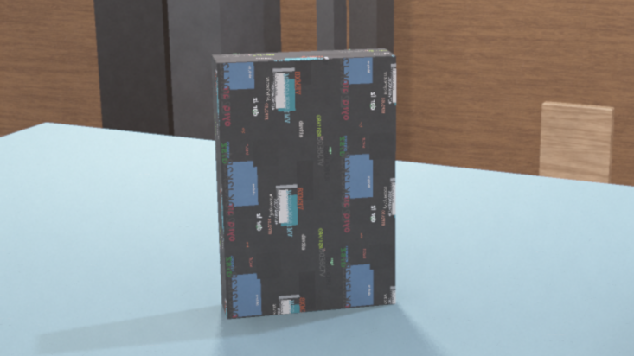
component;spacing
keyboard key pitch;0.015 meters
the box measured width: 0.2 meters
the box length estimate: 0.3 meters
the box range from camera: 1.46 meters
